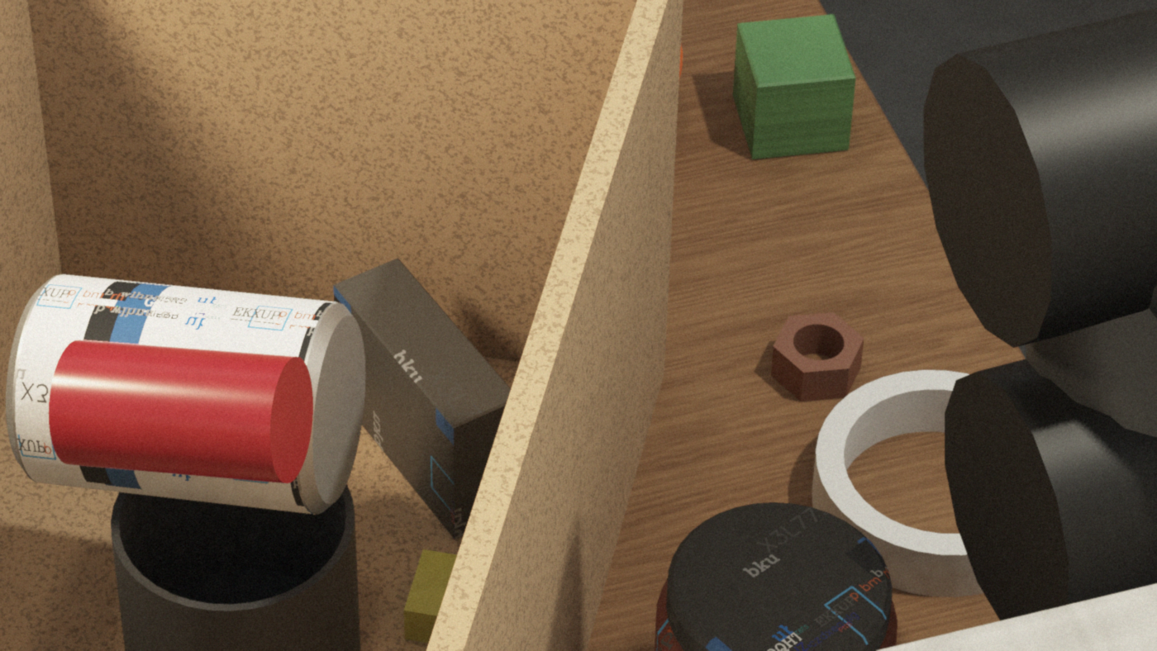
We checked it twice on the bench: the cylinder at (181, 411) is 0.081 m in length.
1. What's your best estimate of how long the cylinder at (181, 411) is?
0.081 m.
